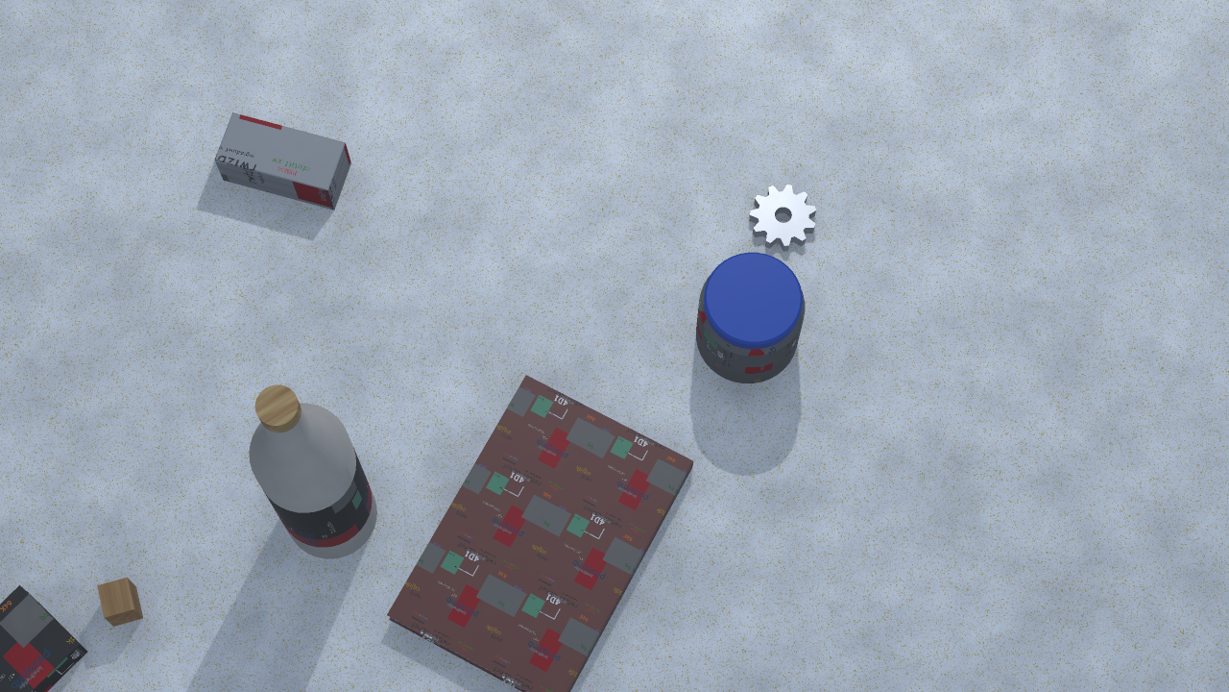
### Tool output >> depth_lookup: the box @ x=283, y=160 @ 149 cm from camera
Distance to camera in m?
1.49 meters.

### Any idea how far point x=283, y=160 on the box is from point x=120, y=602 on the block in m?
0.33 meters.

